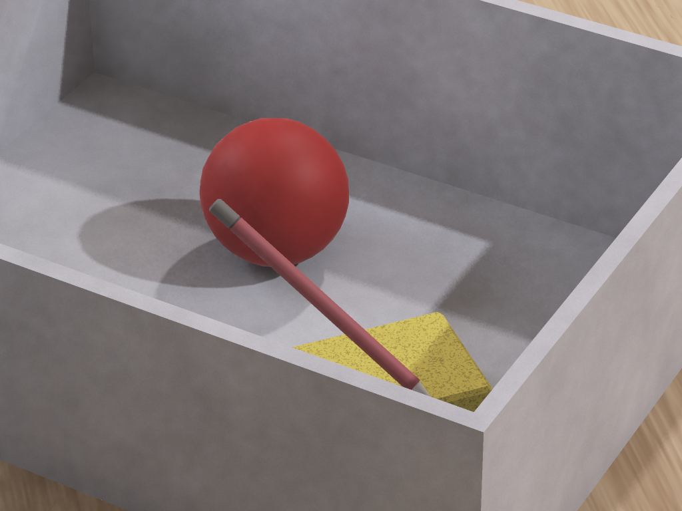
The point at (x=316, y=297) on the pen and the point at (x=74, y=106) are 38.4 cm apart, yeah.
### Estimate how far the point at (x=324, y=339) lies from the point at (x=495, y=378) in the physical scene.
Straight line: 10.9 cm.

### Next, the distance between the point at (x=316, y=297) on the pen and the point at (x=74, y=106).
It's 38.4 cm.

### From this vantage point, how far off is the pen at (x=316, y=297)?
Depth: 143.2 cm.

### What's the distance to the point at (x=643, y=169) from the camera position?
158.6 cm.

